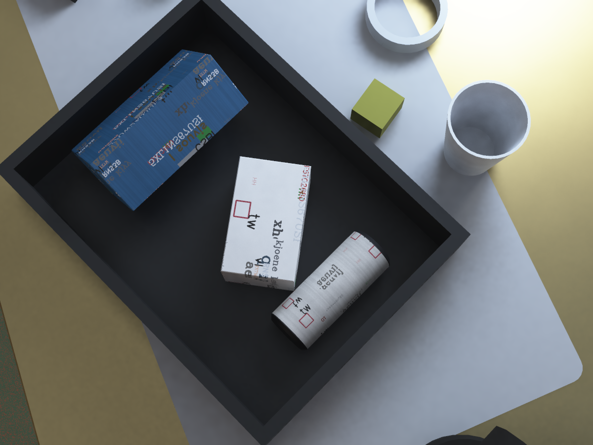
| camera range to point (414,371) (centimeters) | 97.7 |
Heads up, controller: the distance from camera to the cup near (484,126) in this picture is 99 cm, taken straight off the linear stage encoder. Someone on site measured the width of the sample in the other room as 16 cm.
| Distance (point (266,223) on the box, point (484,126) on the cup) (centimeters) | 26.9 |
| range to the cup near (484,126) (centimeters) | 99 |
